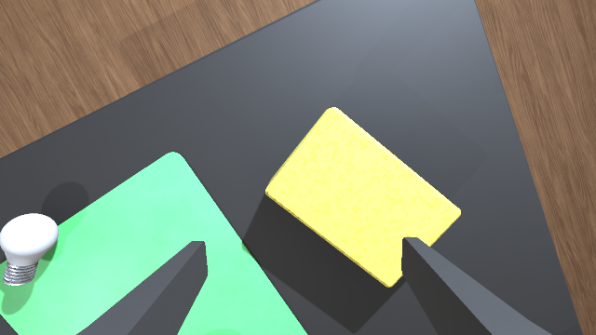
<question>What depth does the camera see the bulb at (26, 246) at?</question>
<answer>about 18.9 centimeters</answer>
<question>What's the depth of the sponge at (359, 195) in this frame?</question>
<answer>about 17.2 centimeters</answer>
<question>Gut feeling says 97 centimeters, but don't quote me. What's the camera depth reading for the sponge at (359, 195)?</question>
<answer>about 17.2 centimeters</answer>
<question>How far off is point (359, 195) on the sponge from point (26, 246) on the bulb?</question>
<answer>about 22 centimeters</answer>
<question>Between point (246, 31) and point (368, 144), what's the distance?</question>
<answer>about 100.8 centimeters</answer>
